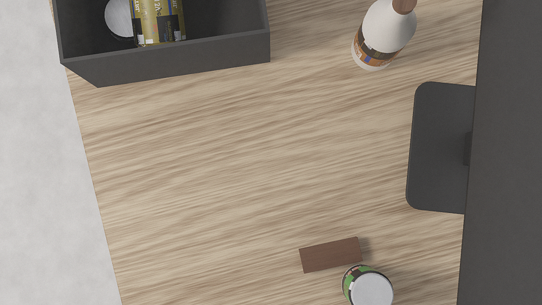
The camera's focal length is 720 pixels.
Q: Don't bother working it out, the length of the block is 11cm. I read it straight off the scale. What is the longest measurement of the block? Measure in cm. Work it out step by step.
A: Real size ≈ 11.0 cm (your figure)
Answer: 11.0 cm
